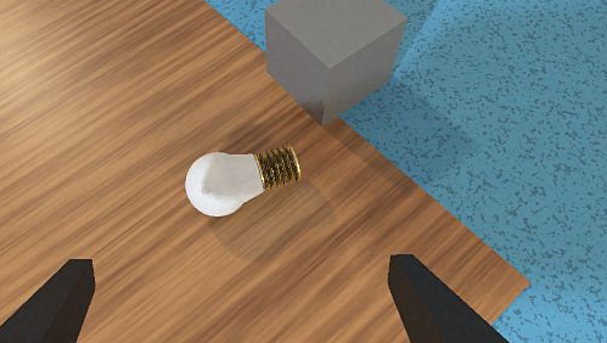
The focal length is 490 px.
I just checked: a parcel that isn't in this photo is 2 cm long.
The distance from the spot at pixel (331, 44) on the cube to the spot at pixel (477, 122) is 7 cm.
